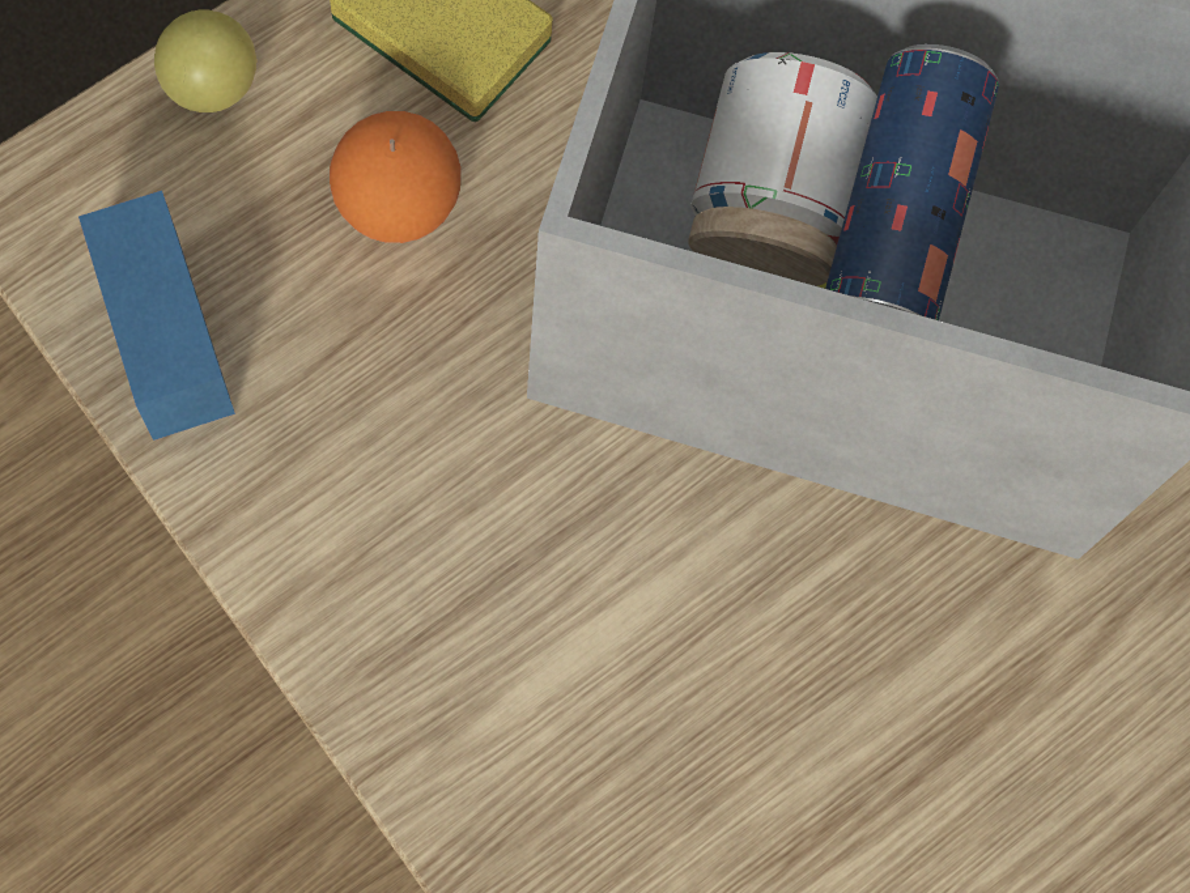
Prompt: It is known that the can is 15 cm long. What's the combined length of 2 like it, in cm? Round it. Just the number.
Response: 30

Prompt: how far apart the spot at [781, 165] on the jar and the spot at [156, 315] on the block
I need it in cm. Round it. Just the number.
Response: 39

